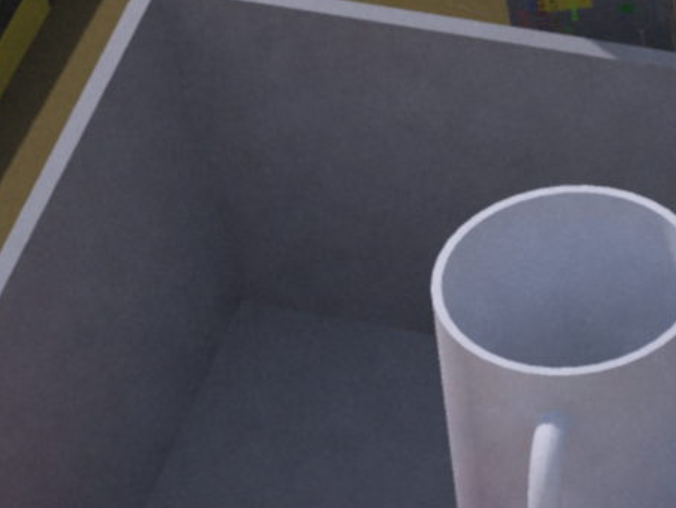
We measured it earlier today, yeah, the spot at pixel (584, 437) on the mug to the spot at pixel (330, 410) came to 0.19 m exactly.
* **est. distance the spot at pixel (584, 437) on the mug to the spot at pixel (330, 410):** 0.19 m
